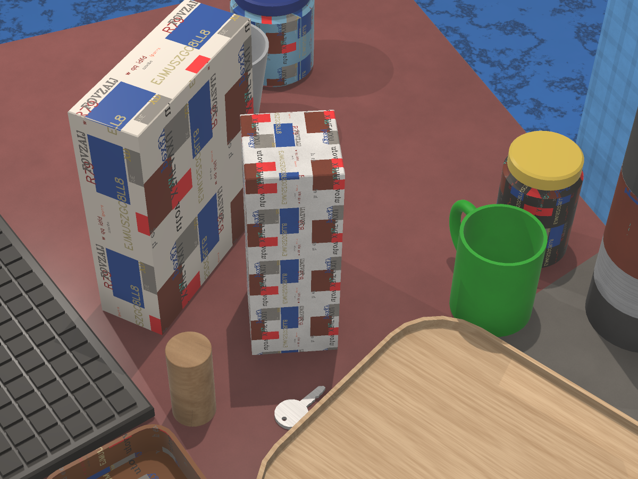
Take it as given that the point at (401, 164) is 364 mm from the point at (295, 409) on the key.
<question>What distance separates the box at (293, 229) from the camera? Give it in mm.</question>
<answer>That's 1014 mm.</answer>
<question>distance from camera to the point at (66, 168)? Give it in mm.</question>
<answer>Depth: 1315 mm.</answer>
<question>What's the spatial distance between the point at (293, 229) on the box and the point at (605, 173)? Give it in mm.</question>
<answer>Straight line: 1162 mm.</answer>
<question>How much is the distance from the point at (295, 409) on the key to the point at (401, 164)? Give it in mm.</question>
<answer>364 mm, as you mentioned.</answer>
